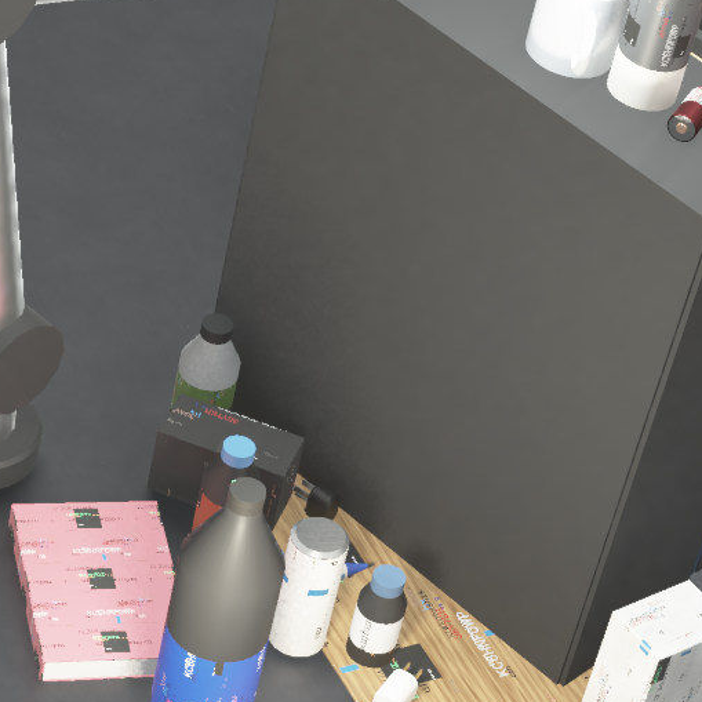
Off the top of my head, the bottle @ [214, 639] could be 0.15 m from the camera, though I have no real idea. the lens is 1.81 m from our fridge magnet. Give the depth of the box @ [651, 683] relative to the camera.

About 2.5 m.

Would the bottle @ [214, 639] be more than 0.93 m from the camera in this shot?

Yes.

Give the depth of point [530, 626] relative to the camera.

About 2.68 m.

